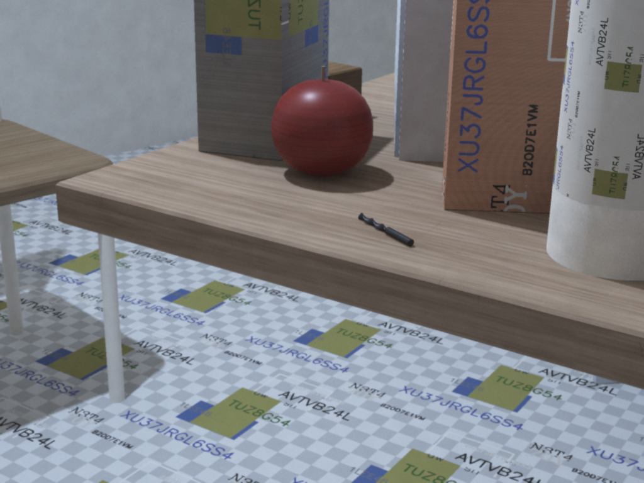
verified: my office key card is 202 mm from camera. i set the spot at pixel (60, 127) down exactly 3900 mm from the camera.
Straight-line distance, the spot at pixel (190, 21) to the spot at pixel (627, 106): 3746 mm.
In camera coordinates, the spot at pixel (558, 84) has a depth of 740 mm.
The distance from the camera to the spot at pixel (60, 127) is 3900 mm.
